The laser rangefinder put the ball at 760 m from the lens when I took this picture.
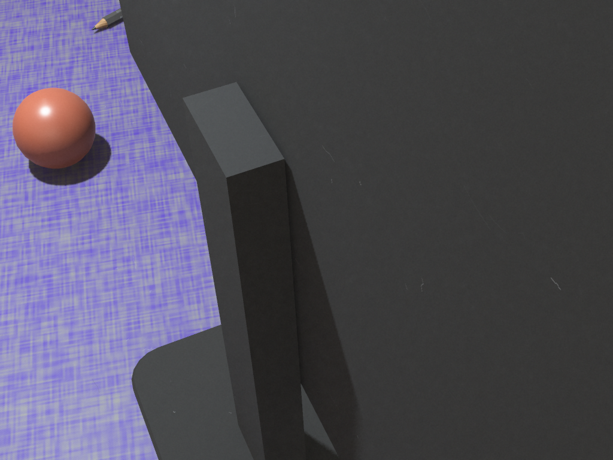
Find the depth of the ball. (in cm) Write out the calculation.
760 m can't be right, so I'll go by the picture.
True size ≈ 6.5 cm
Edges: (12, 128), (95, 128)
Apparent size = 95 − 12 = 83 px
Focal length ≈ 930 px
Distance = focal length × true size ÷ apparent size = 930 × 6.5 ÷ 83 = 72.8 cm
